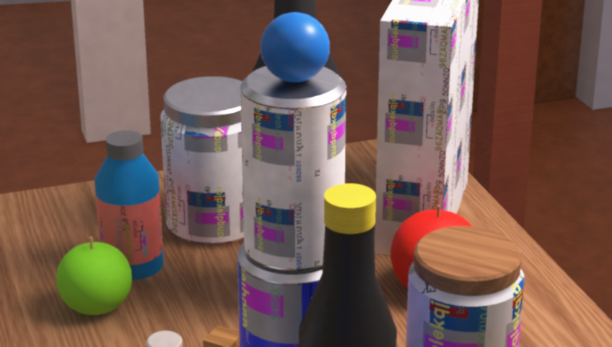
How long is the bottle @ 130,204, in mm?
Along its longest axis, the bottle @ 130,204 measures 127 mm.
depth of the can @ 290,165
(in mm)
The range from the camera to the can @ 290,165 is 841 mm.
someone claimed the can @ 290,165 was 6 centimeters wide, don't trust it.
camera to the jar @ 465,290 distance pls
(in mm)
The distance between the lens and the jar @ 465,290 is 921 mm.
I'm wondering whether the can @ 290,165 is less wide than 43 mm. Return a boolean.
false
